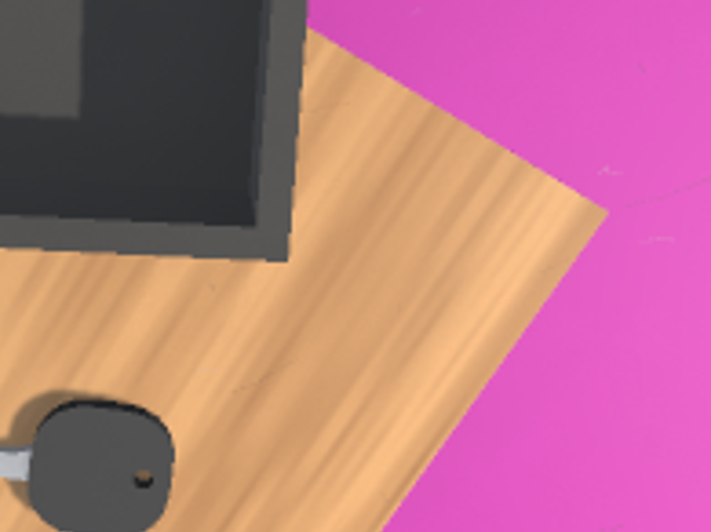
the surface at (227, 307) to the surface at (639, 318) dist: 7.8 cm
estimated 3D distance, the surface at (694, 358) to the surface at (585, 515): 3.8 cm
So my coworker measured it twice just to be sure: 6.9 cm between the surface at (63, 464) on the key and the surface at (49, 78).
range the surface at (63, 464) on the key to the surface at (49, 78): 6.9 cm
